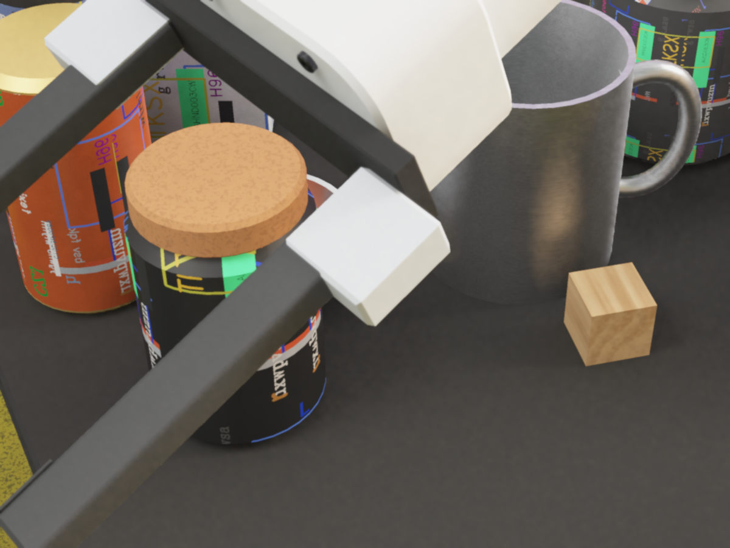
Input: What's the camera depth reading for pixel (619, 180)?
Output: Close to 59.2 cm.
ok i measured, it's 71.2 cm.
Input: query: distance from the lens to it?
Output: It's 71.2 cm away.
